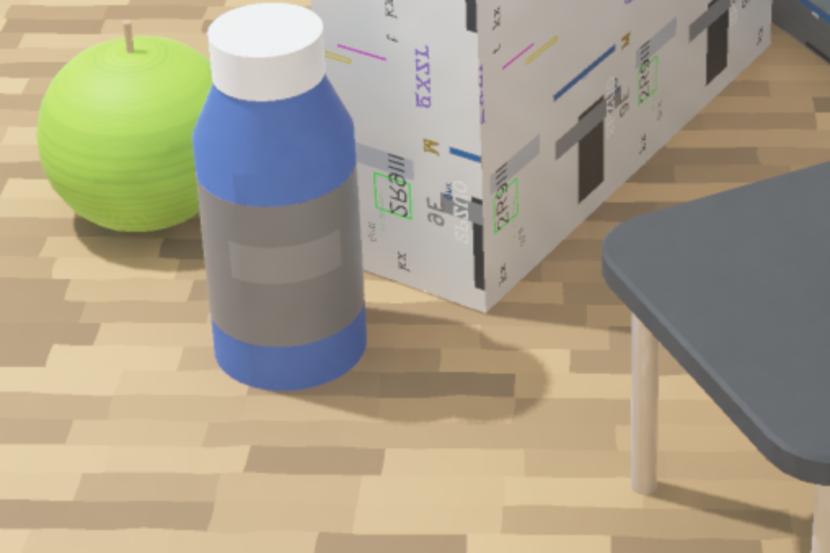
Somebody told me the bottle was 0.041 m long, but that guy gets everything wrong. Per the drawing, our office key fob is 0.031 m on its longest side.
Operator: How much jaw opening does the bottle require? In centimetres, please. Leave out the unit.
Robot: 4.2
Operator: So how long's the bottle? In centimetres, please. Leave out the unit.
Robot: 10.8
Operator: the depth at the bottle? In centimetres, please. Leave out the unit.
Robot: 57
